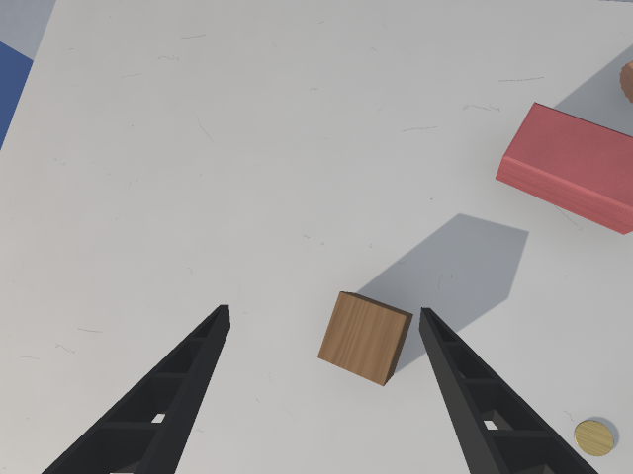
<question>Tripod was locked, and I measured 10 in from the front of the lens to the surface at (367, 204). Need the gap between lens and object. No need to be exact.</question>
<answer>10 in</answer>
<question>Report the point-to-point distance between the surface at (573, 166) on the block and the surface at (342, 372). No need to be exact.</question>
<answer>roughly 6 in</answer>
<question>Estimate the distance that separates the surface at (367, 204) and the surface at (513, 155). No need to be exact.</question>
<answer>roughly 3 in</answer>
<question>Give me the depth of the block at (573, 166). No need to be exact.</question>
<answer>roughly 7 in</answer>
